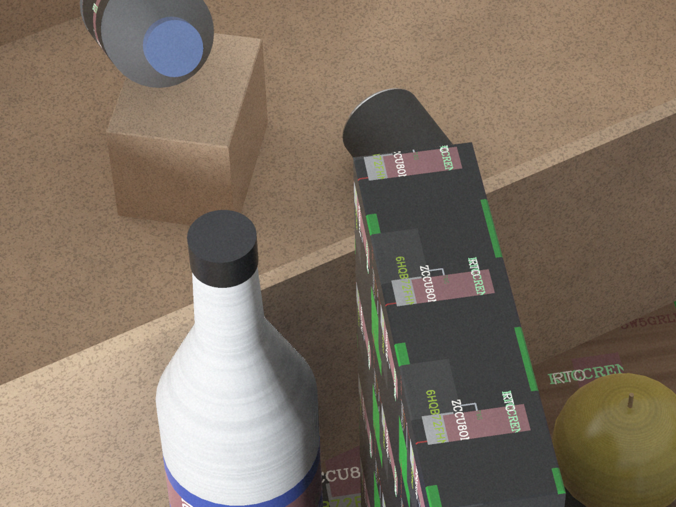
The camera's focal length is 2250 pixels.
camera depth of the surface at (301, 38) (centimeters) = 147
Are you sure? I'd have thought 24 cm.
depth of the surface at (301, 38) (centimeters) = 147
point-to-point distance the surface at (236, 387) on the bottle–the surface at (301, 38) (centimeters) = 50
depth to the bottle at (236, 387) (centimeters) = 101
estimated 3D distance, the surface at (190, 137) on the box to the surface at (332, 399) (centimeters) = 19
